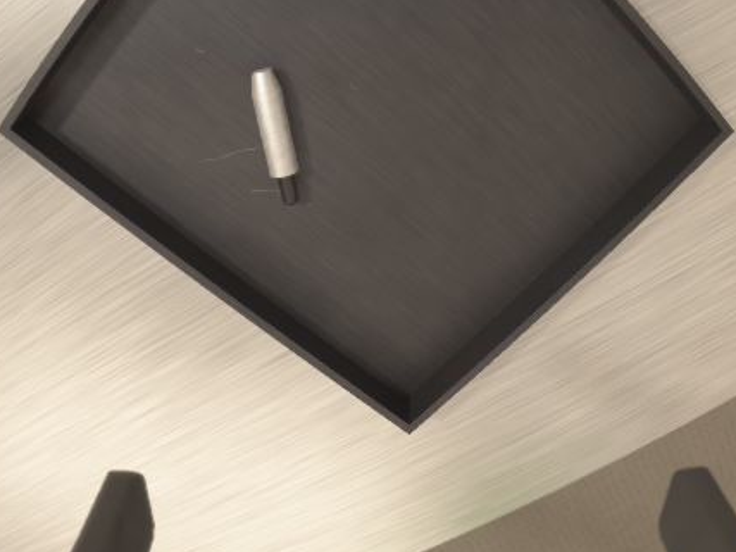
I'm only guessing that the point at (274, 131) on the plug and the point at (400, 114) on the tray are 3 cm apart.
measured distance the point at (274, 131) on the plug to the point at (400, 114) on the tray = 4 cm
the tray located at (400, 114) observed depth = 24 cm
